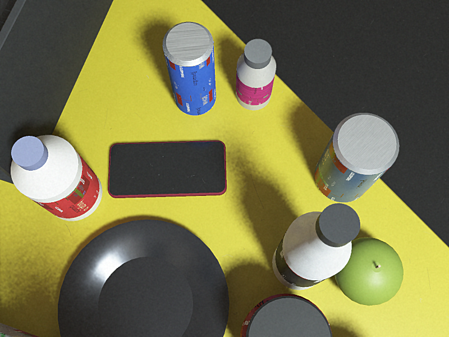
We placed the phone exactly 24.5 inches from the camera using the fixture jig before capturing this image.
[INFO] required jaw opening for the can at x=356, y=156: 2.5 inches
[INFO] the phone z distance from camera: 24.5 inches
